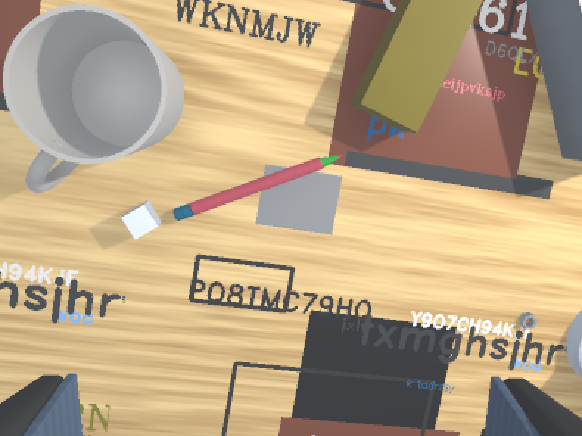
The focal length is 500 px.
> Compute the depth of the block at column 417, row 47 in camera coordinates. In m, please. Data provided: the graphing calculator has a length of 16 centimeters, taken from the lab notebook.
The block at column 417, row 47 is at a depth of 0.36 m.
